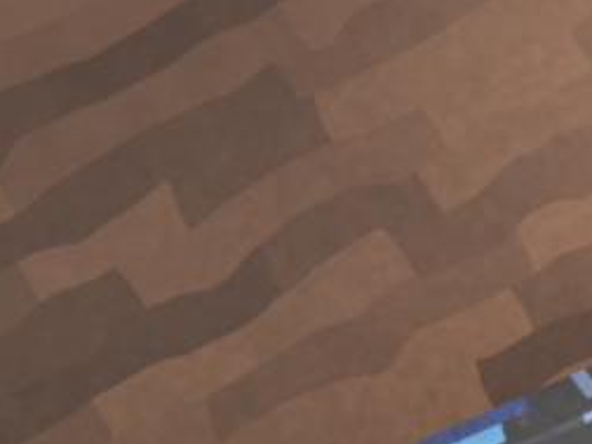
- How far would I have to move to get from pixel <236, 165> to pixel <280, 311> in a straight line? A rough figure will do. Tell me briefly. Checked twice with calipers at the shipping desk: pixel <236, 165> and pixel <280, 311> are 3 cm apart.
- Straight line: 3 cm.
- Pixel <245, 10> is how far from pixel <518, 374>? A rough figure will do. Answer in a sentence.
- It comes to 9 cm.
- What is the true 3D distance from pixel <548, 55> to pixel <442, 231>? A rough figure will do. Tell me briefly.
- Straight line: 4 cm.
